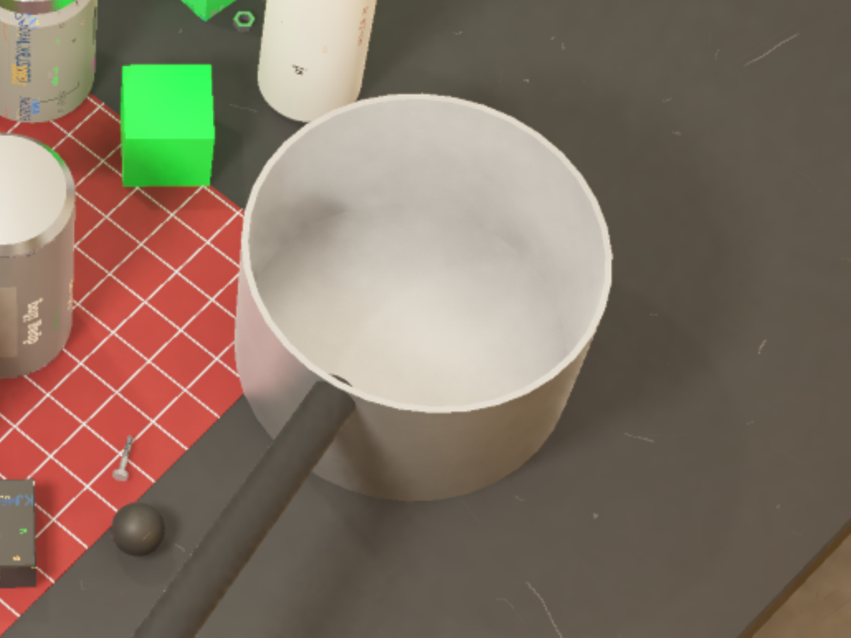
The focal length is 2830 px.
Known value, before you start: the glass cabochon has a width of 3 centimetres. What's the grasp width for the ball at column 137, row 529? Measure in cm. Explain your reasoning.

Distance: about 130.0 cm
Endpoints: (119, 547), (156, 510)
Apparent span = sqrt((156 - 119)^2 + (547 - 510)^2) = 52 px
Actual span = distance * apparent span / focal length = 130.0 * 52 / 2830 = 2.4 cm
